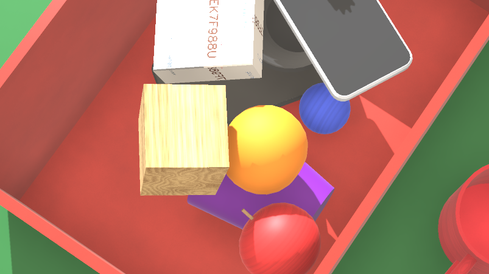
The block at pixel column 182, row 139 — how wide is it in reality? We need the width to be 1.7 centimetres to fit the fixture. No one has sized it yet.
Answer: Just about 6 centimetres.
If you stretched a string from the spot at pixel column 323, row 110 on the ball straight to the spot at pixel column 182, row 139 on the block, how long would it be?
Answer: Close to 17 centimetres.
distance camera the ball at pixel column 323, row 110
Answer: Its depth is about 74.6 centimetres.
